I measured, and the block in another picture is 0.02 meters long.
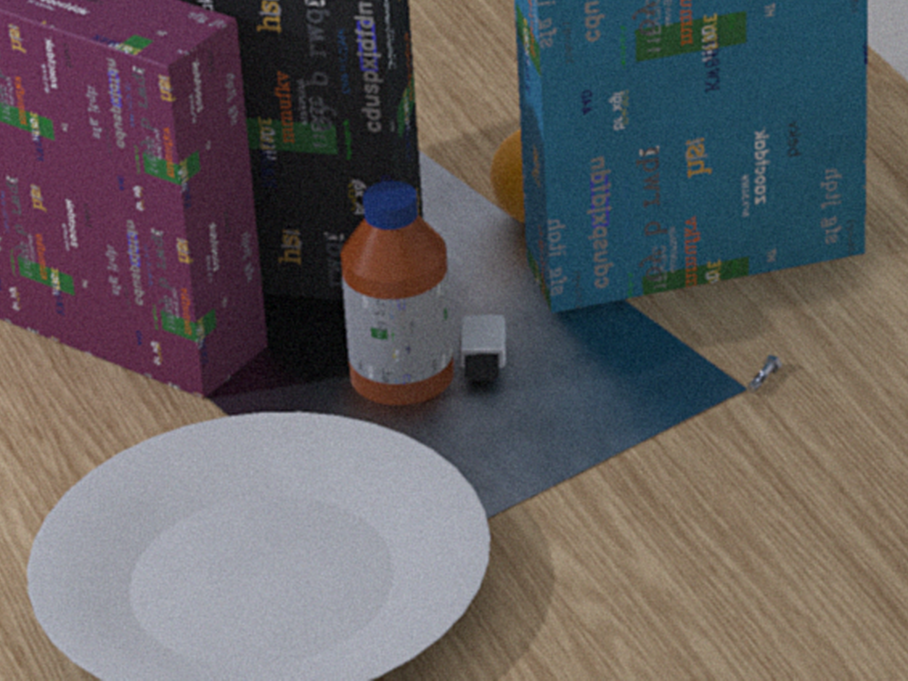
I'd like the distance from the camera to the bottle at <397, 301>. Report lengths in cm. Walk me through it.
Actual size ~ 13.3 cm
Endpoints: (388, 181), (404, 404)
Apparent size = sqrt((404 - 388)**2 + (404 - 181)**2) = 224 px
Focal length ~ 3580 px
Distance from the camera = focal length * actual size / apparent size = 3580 * 13.3 / 224 = 212.6 cm
